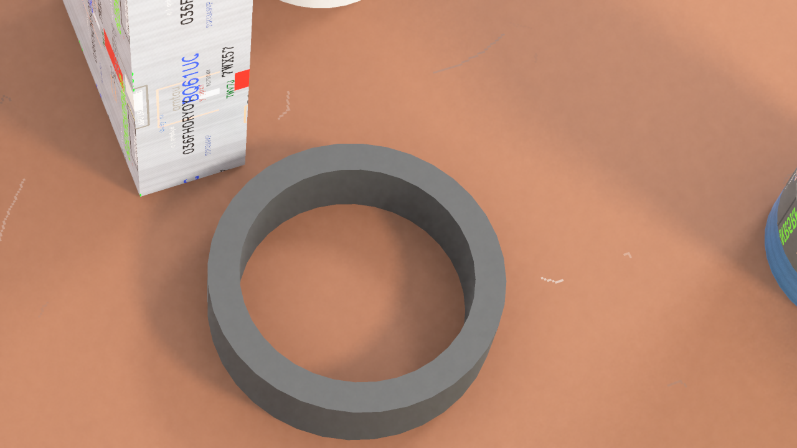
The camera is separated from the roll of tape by 56.4 centimetres.
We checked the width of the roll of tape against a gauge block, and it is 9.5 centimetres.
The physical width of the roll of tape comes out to 9.5 centimetres.
